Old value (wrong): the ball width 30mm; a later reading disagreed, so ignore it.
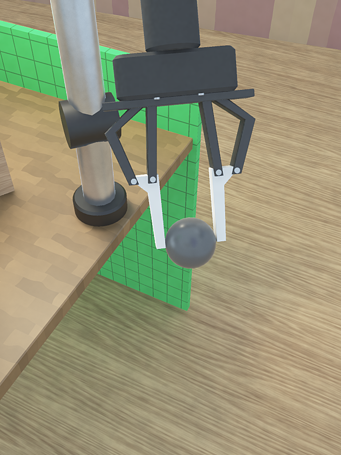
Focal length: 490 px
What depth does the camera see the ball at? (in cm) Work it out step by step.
True size ≈ 4.1 cm
Edges: (165, 243), (216, 243)
Size in pixels = 216 - 165 = 51 px
Distance = focal length × true size / size in pixels = 490 × 4.1 / 51 = 39.4 cm
